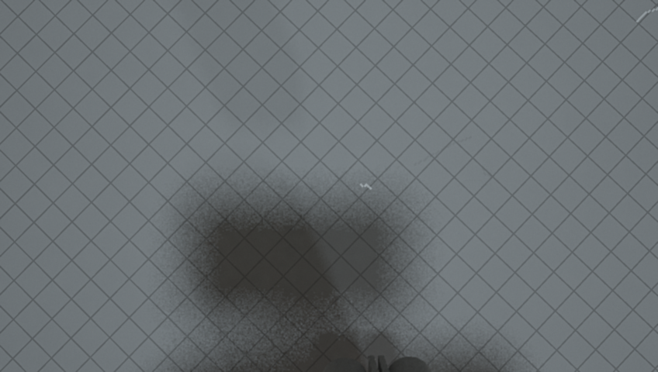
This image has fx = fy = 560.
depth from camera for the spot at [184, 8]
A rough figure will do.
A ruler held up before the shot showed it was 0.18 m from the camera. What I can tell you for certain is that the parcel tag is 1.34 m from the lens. 0.18 m
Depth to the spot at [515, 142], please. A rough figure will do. around 0.18 m
